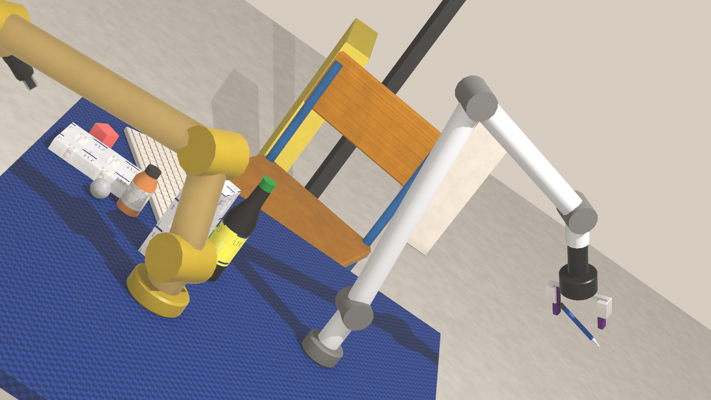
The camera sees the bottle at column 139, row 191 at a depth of 2.79 metres.
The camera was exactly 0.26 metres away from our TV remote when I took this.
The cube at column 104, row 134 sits 2.96 metres from the camera.
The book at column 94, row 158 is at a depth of 2.86 metres.
